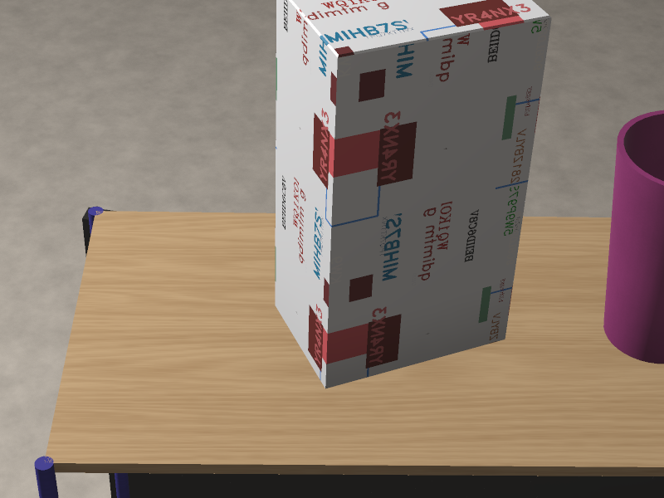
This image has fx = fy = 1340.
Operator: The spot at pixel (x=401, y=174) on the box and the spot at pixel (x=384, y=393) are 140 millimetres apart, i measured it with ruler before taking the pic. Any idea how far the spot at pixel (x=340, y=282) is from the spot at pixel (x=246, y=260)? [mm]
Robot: 150
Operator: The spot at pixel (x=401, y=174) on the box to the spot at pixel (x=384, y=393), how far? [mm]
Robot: 140
